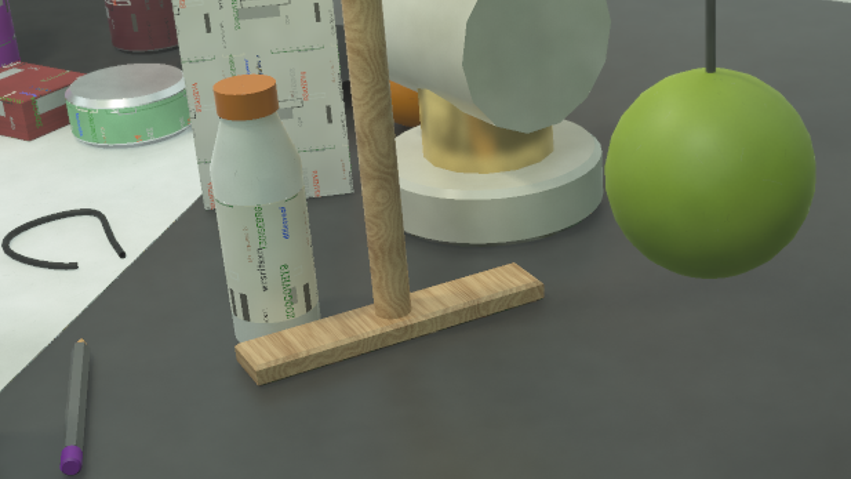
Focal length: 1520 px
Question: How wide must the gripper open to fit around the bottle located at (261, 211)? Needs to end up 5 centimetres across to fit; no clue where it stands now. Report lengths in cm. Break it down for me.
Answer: Distance: about 74.6 cm
Endpoints: (217, 212), (306, 198)
Span in the image = sqrt((306 - 217)^2 + (212 - 198)^2) = 90 px
Physical span = distance * span in the image / focal length = 74.6 * 90 / 1520 = 4.4 cm
